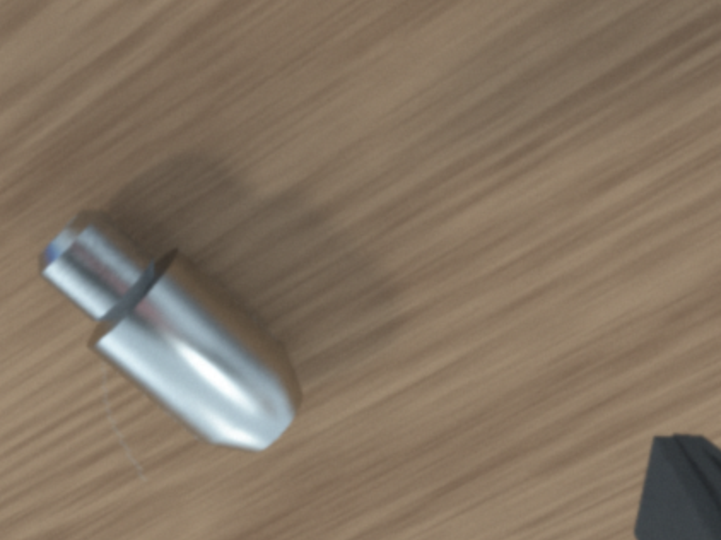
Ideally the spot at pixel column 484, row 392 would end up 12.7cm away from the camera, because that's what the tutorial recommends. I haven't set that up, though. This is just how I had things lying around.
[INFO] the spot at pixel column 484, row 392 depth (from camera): 14.6cm
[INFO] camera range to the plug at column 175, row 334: 12.1cm
